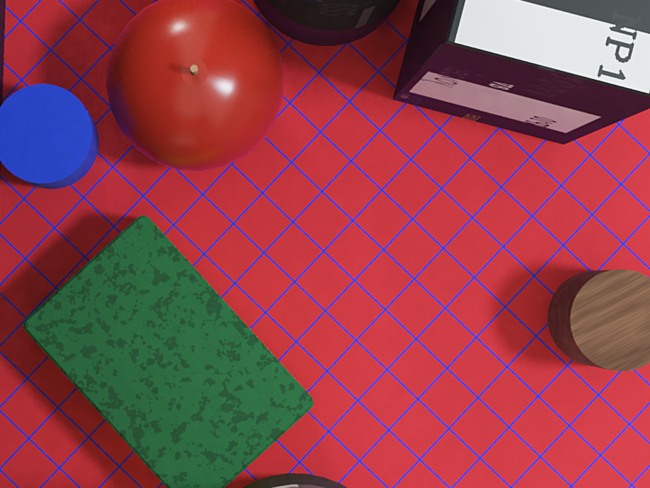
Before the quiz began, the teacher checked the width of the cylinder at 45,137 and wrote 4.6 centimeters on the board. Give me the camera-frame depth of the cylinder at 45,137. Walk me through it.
Physical span ≈ 4.6 cm (from the question)
Edge pixels: (7, 98), (84, 175)
Span in pixels = √((84 - 7)² + (175 - 98)²) = 109 px
Focal length ≈ 1830 px
Distance from the camera = focal length · physical span / span in pixels = 1830 · 4.6 / 109 = 77.2 cm
